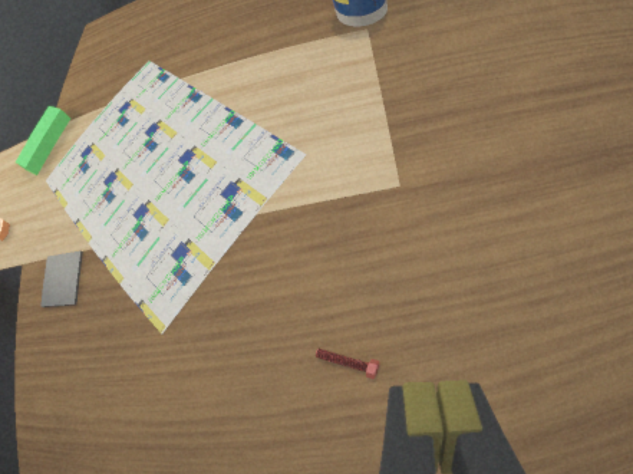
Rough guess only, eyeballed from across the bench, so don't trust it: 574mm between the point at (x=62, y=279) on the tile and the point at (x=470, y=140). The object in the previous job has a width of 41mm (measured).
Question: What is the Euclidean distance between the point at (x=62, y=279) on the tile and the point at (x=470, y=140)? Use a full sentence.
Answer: In the real scene, the point at (x=62, y=279) on the tile and the point at (x=470, y=140) are separated by 440mm, point to point.

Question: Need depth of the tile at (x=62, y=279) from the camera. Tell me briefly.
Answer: The depth of the tile at (x=62, y=279) is 415mm.

